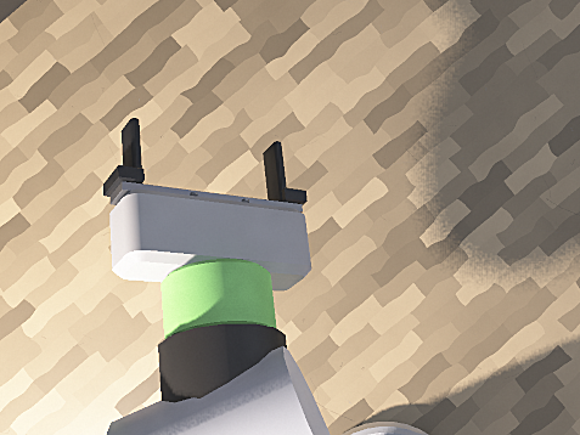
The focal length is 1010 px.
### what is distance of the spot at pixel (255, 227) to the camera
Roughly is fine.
61 centimeters.

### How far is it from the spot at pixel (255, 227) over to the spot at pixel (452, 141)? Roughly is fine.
27 centimeters.

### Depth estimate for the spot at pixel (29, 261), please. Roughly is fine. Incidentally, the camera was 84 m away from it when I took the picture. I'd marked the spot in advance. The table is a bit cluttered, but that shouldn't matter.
About 84 centimeters, going by the photo. Is 84 m a typo?

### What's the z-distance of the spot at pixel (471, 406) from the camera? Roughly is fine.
81 centimeters.

